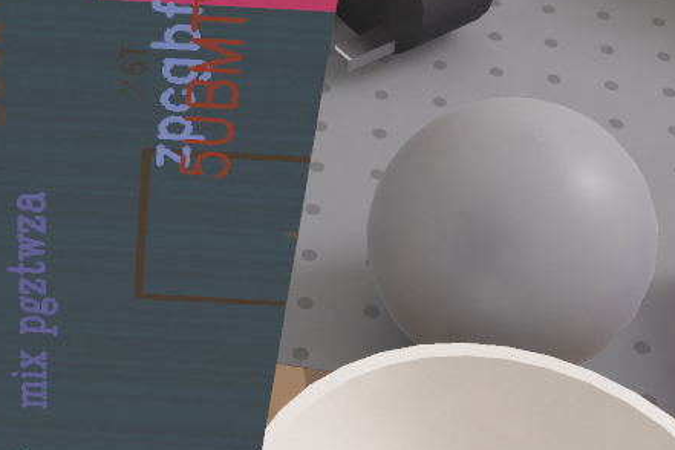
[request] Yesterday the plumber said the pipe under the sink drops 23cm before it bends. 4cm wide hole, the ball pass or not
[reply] No
